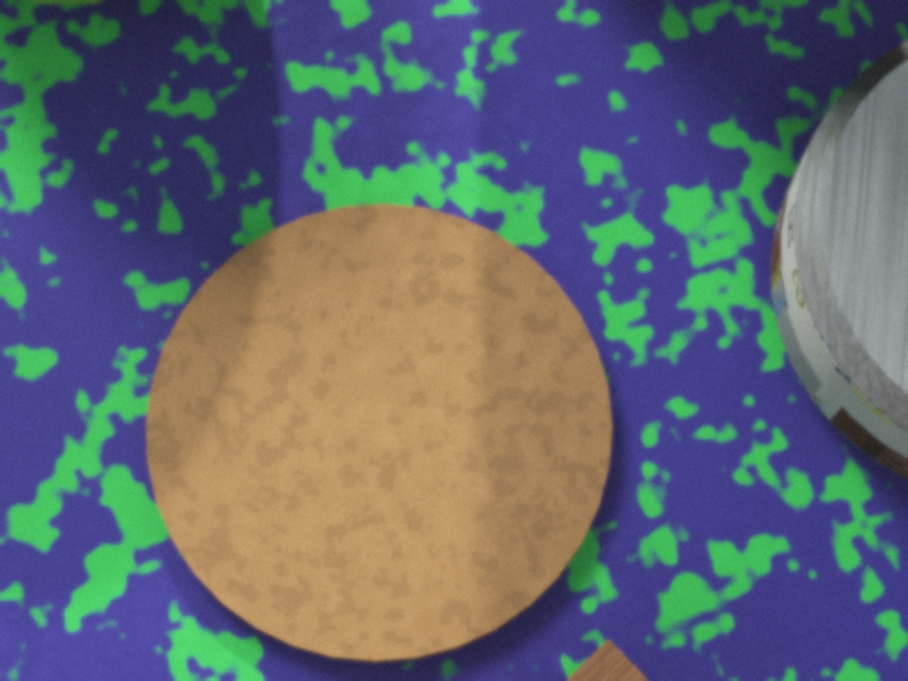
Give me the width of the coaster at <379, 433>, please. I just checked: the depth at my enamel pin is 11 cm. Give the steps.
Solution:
Depth ≈ 35.6 cm
Edges: (215, 595), (542, 269)
Span in pixels = √((542 − 215)² + (595 − 269)²) = 462 px
Focal length ≈ 1930 px
Real span = depth × span in pixels / focal length = 35.6 × 462 / 1930 = 8.5 cm
